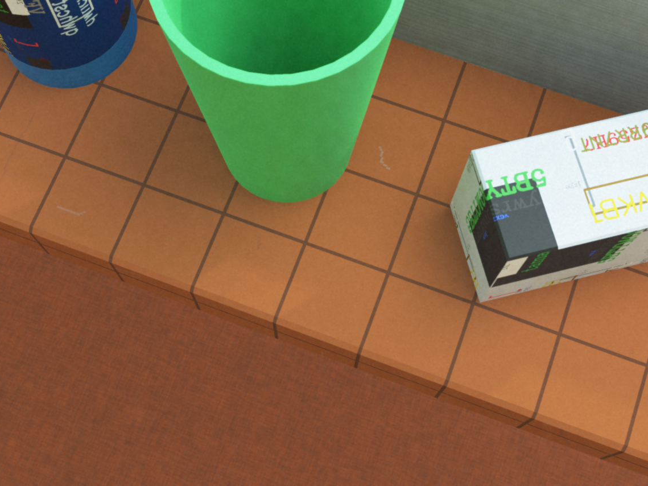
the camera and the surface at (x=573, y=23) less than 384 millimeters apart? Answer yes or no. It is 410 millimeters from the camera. no
